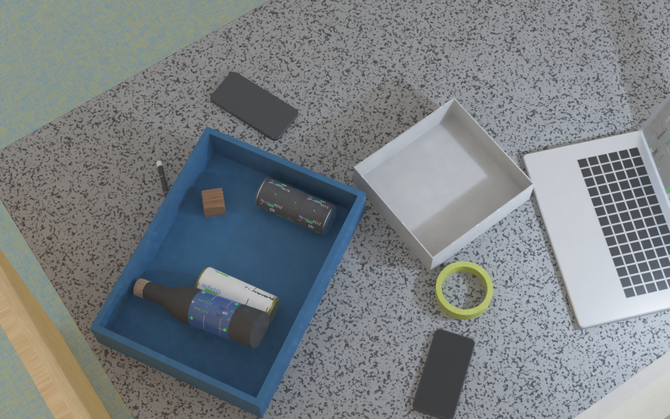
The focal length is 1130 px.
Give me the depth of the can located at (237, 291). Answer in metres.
About 1.84 meters.

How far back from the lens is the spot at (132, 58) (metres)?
About 3.11 meters.

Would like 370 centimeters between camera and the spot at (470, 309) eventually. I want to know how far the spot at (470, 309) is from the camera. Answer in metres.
About 1.86 meters.

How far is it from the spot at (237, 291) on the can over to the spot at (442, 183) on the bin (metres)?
About 0.41 meters.

